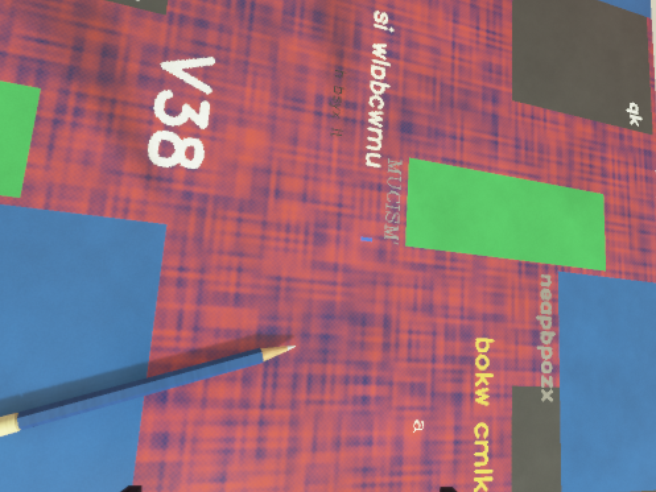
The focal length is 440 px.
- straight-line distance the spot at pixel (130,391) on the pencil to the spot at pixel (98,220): 8.8 centimetres.
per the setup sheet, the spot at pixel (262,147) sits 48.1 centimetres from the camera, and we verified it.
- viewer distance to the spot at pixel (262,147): 48.1 centimetres.
